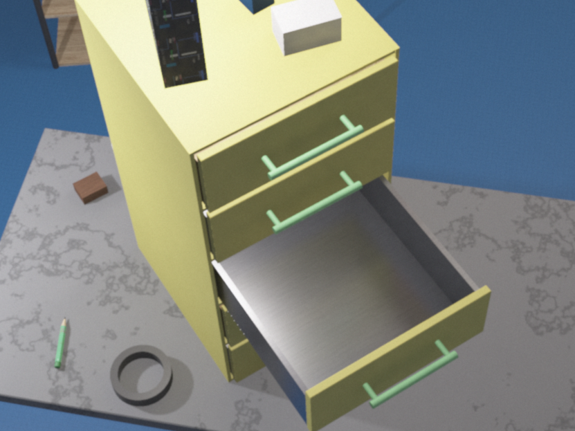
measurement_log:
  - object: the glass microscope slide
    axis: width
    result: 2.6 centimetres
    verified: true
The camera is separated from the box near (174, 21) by 141 centimetres.
